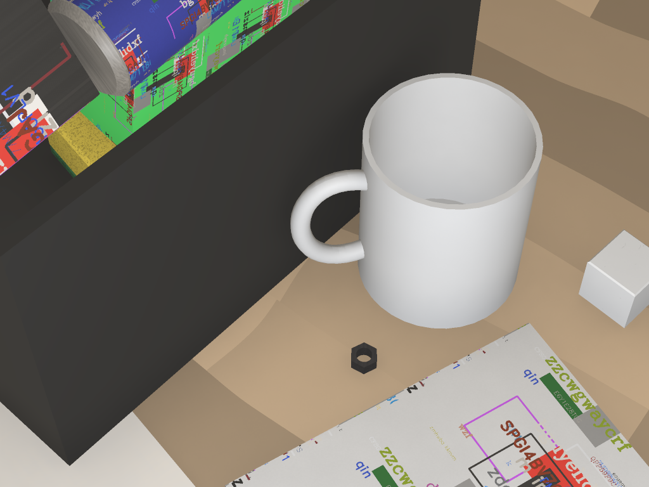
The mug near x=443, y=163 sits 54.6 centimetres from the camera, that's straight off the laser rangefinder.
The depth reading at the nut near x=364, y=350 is 51.9 centimetres.
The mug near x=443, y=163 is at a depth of 54.6 centimetres.
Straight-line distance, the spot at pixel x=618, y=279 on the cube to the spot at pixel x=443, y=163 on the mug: 8.6 centimetres.
